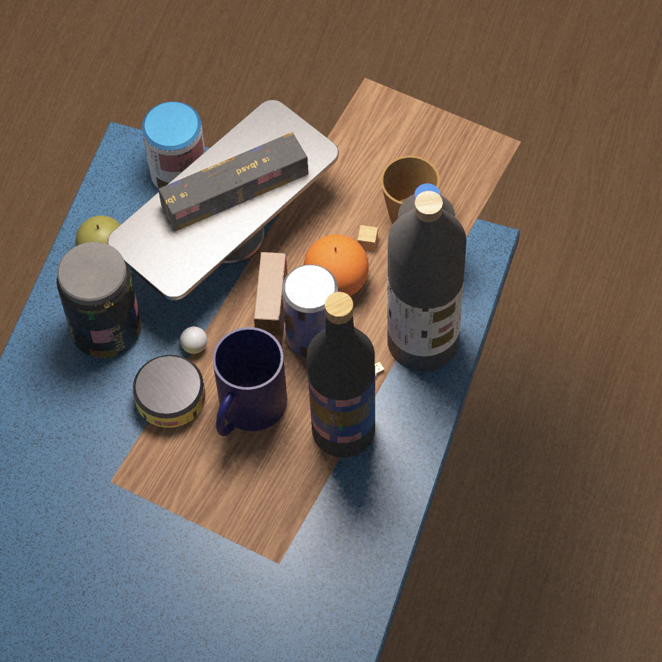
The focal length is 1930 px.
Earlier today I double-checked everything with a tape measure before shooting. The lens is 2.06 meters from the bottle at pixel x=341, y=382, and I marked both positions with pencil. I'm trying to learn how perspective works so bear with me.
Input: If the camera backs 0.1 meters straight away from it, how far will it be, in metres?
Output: 2.16
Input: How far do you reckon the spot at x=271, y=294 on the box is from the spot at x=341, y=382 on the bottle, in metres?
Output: 0.23
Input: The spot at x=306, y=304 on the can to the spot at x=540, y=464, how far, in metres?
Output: 1.02
